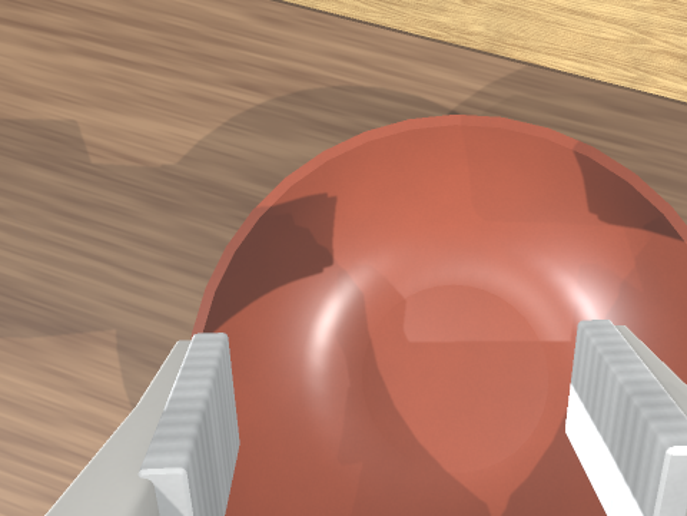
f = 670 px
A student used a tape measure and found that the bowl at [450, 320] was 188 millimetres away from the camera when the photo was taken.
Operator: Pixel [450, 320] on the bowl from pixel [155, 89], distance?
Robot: 117 millimetres
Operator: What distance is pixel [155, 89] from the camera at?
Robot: 214 millimetres
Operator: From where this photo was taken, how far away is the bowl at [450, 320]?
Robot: 188 millimetres
